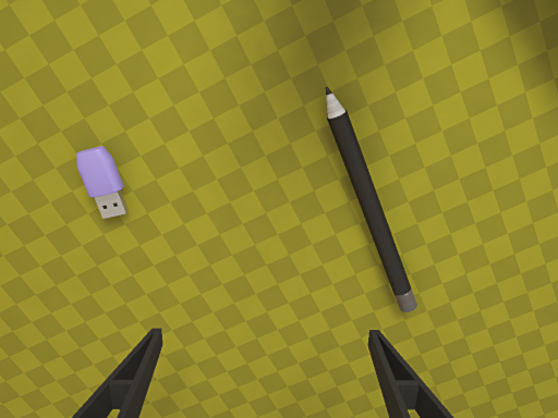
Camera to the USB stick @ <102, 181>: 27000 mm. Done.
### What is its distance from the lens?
27000 mm can't be right. It looks like about 203 mm.

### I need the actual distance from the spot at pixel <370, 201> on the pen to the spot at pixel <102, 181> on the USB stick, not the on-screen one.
125 mm.

